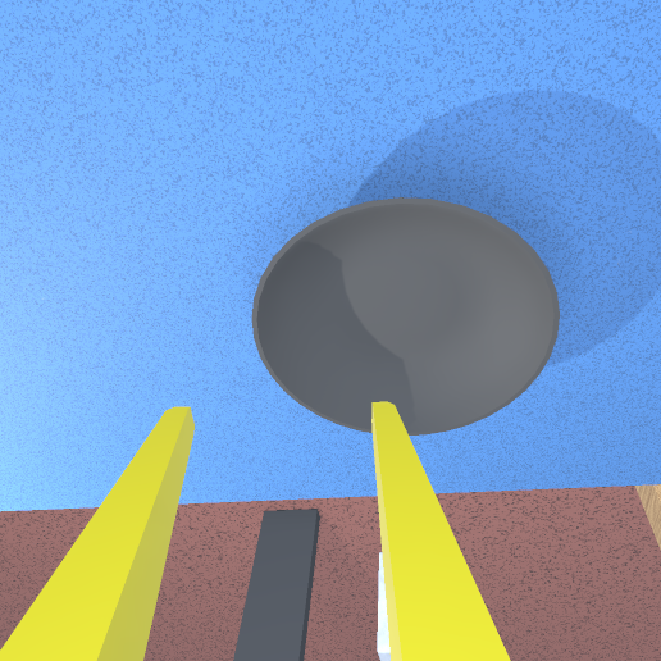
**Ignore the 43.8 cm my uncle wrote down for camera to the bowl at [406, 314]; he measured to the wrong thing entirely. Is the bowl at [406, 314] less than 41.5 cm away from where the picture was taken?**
Yep

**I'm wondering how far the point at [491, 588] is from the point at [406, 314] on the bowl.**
Looks like 234.4 cm.

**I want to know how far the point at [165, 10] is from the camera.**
The camera is 24.9 cm from the point at [165, 10].

